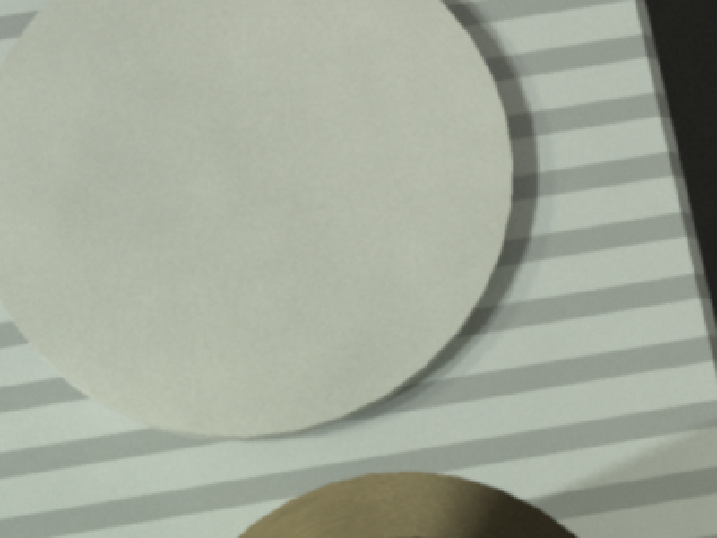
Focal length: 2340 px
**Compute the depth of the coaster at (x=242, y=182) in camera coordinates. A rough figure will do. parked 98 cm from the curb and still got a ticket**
37 cm

